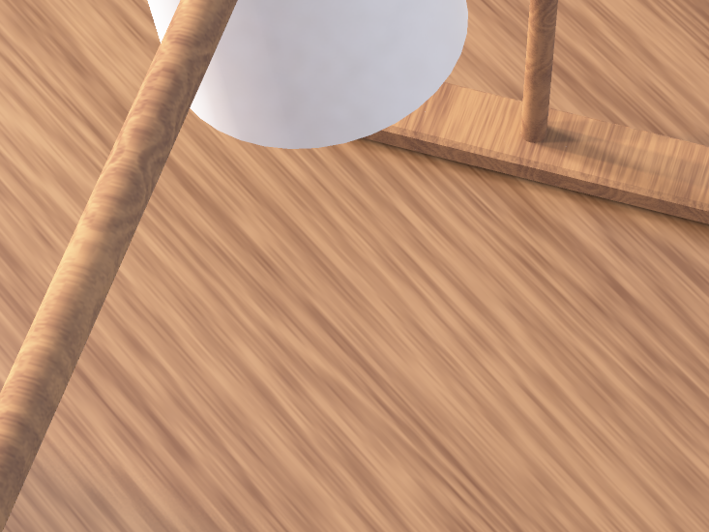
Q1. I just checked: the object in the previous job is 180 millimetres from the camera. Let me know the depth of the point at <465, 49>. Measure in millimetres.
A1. 1082

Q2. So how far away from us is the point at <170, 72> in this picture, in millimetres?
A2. 502

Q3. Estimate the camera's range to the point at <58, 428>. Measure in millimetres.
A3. 983

